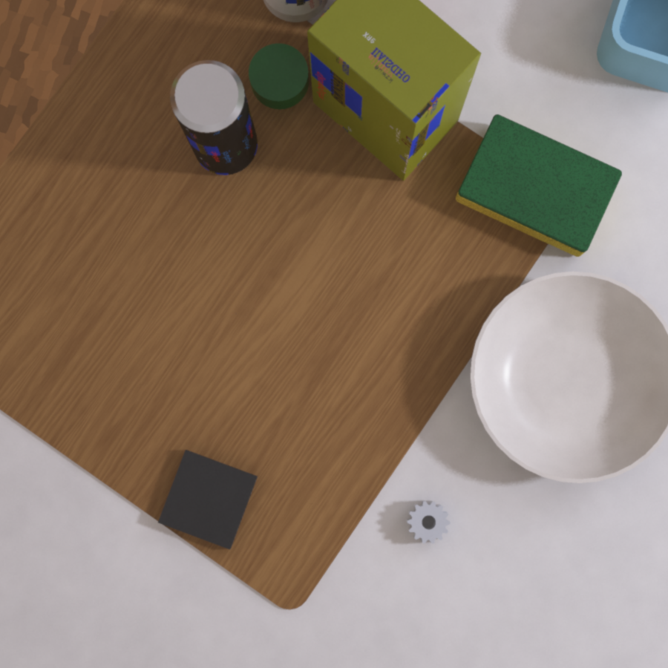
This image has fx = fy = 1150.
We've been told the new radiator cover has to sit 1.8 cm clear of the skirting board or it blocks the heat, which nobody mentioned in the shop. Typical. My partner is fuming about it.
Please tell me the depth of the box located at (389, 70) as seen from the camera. 78.3 cm
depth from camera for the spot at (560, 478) 88.1 cm
